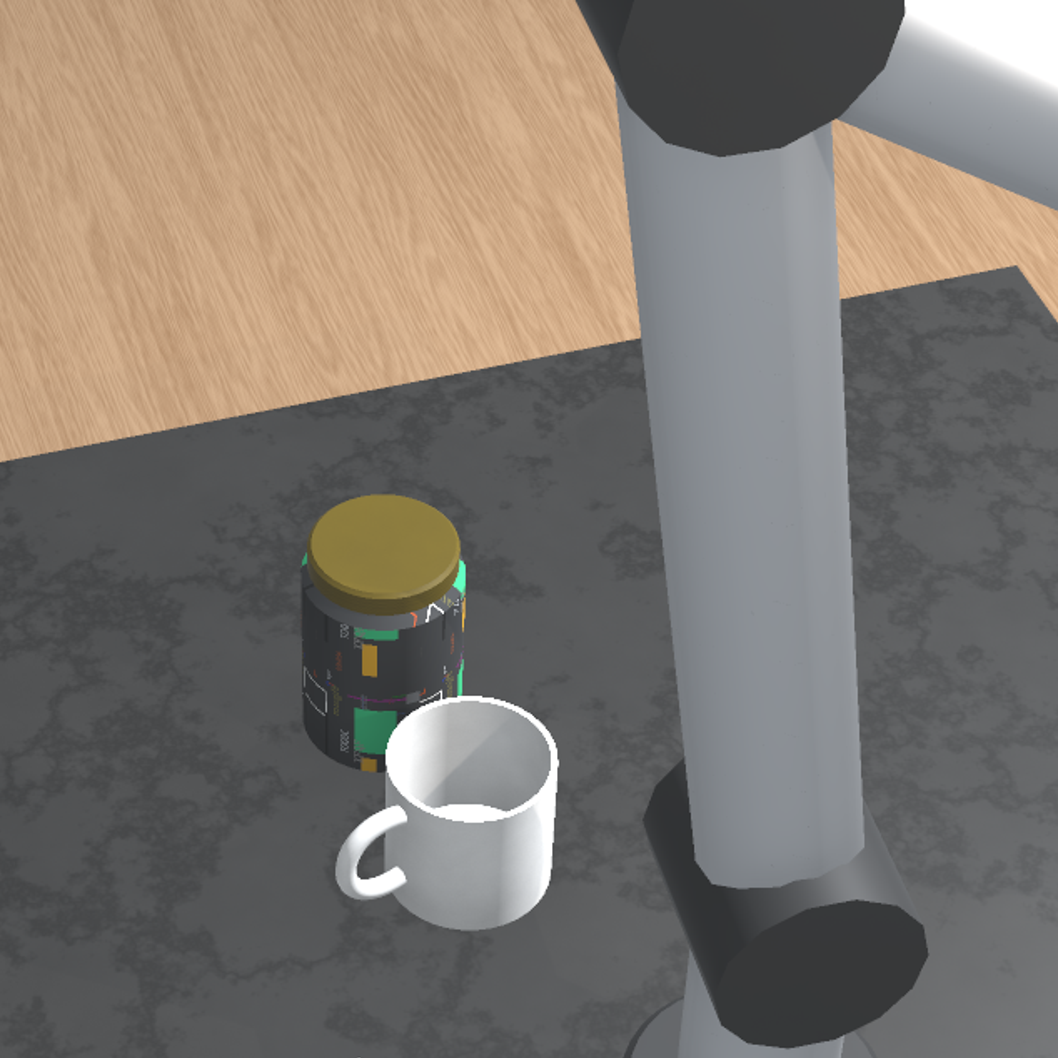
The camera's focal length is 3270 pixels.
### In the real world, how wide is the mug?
Approximately 0.09 m

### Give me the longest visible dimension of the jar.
Approximately 0.14 m

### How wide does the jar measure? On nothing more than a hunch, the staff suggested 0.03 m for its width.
Approximately 0.08 m

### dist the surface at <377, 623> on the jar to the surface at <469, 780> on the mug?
Approximately 0.1 m

